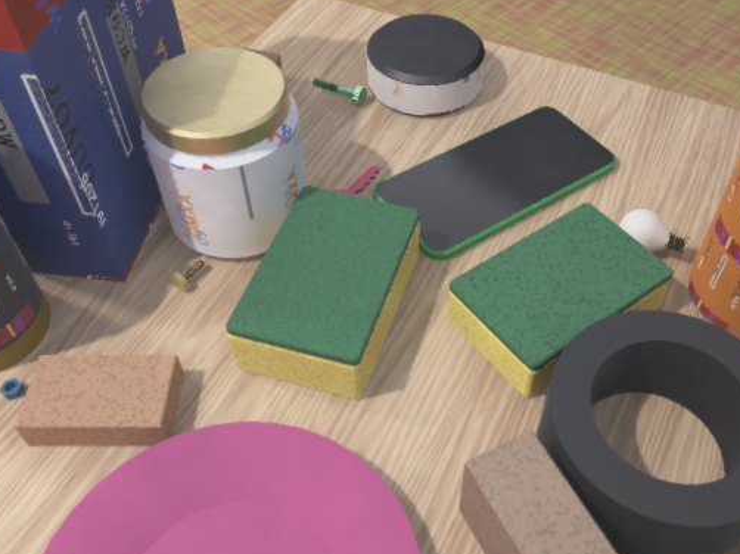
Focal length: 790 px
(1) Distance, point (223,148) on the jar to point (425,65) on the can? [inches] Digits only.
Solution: 7.5
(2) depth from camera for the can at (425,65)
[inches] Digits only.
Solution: 21.5
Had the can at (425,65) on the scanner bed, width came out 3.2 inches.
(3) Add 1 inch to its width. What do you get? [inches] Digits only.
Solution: 4.2
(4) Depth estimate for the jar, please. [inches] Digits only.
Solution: 16.2
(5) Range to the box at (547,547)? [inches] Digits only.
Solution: 12.6
